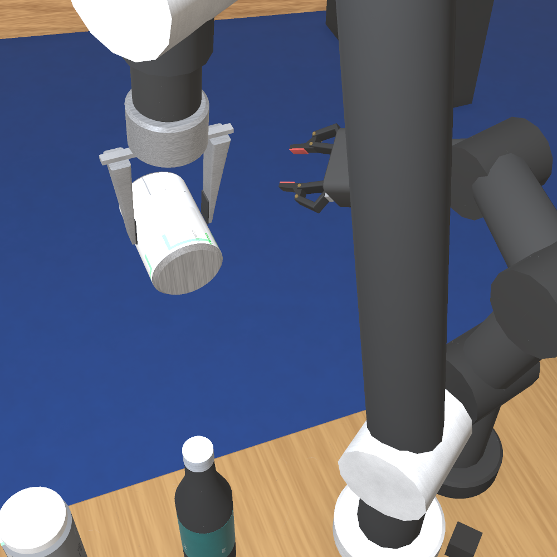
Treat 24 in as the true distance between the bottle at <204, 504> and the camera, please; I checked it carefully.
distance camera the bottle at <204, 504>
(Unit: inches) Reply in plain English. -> That's given as 24 in.
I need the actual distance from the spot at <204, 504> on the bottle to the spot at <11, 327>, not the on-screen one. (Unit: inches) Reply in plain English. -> 41.7 in
